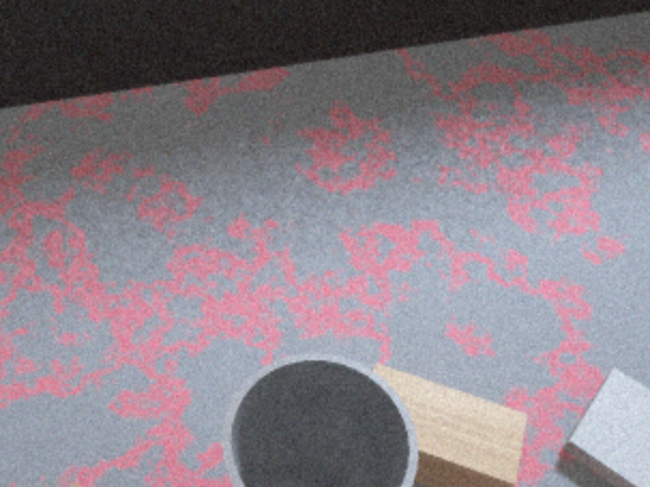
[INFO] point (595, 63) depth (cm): 53
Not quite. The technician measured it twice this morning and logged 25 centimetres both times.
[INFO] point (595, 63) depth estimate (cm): 25
